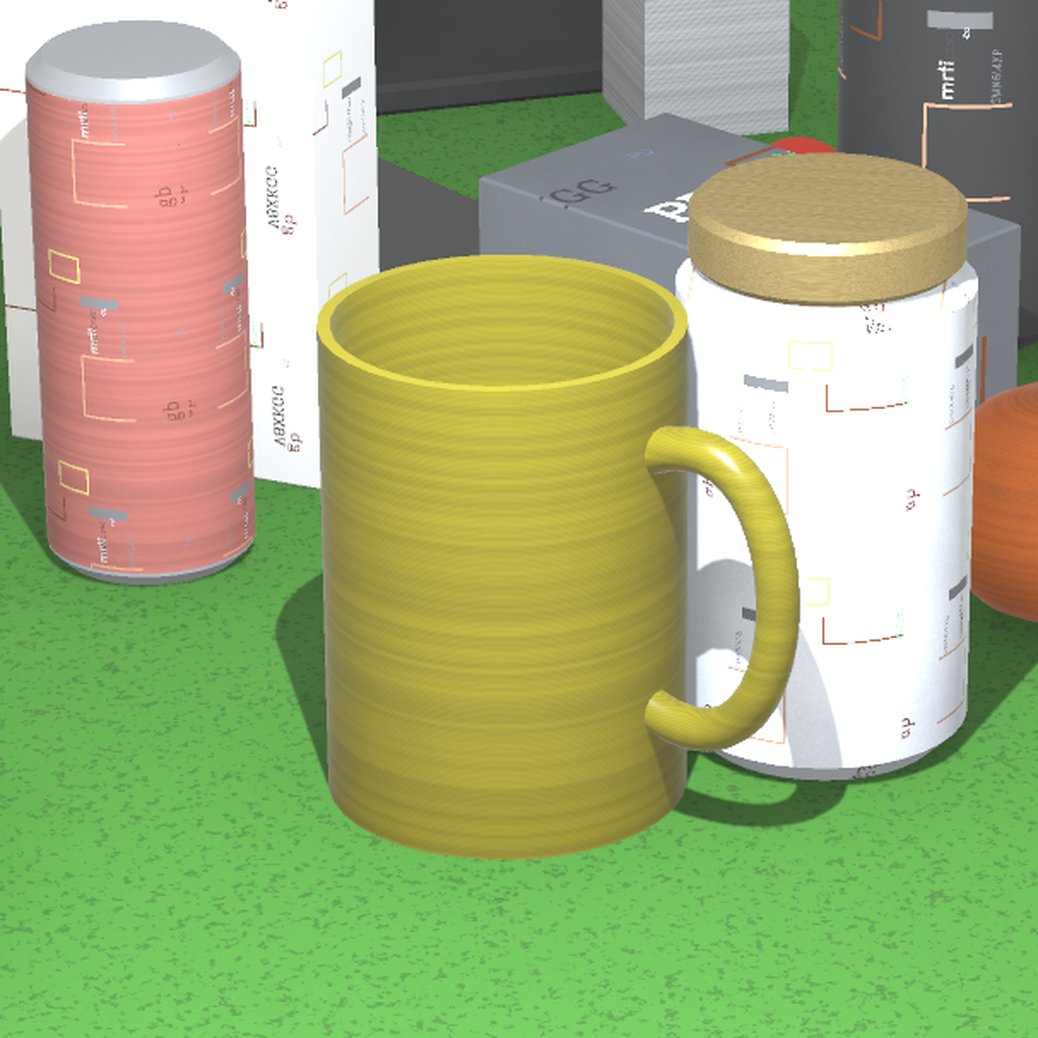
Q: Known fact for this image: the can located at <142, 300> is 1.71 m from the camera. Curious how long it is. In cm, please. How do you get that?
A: Depth ≈ 171.0 cm, as given
Edges: (130, 20), (157, 584)
Apparent span = √((157 − 130)² + (584 − 20)²) = 565 px
Focal length ≈ 5540 px
Real span = depth × apparent span / focal length = 171.0 × 565 / 5540 = 17.4 cm
